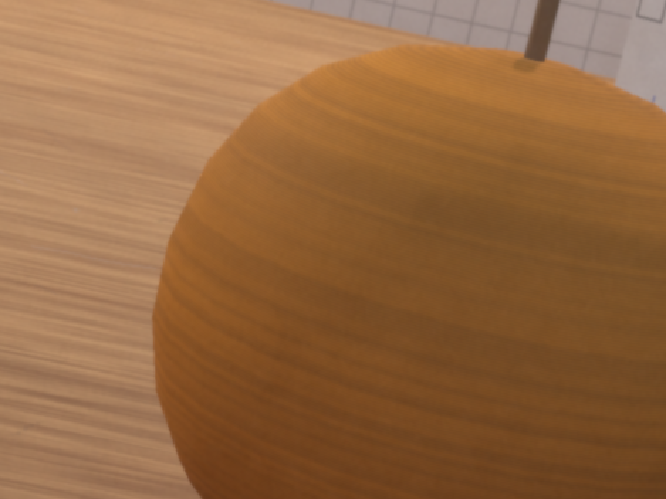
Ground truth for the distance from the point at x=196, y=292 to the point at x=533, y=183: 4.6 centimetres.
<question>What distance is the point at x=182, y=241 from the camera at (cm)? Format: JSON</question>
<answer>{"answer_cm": 25.1}</answer>
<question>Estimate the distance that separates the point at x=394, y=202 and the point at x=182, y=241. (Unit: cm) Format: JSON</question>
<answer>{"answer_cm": 3.6}</answer>
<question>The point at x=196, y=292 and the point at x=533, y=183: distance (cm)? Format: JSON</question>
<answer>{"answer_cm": 4.6}</answer>
